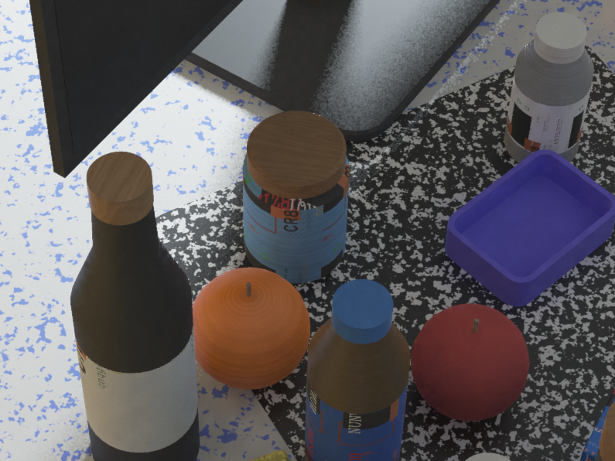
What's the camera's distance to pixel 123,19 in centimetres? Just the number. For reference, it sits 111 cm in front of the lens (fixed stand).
111
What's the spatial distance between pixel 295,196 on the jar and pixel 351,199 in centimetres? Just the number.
13
